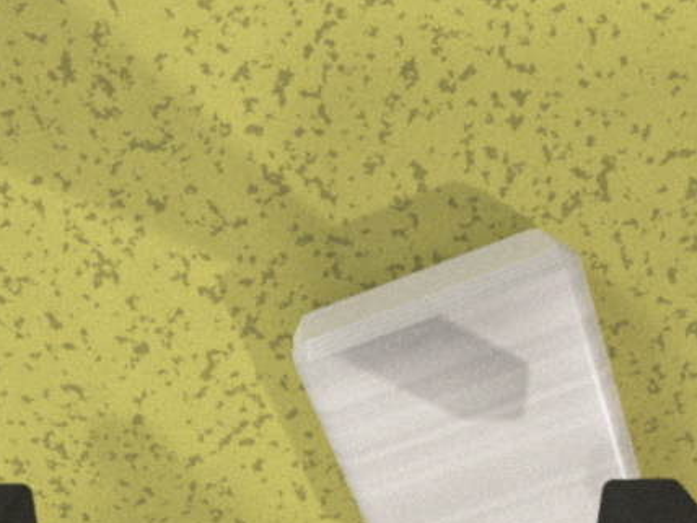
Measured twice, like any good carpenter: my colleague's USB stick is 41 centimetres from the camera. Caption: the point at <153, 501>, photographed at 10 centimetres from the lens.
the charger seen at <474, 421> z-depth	8.4 centimetres.
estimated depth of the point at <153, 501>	10 centimetres.
